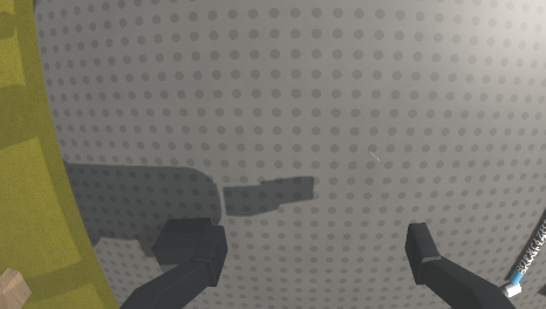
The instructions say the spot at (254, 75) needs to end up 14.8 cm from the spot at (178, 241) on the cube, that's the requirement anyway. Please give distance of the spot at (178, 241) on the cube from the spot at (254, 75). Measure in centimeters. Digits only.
11.6

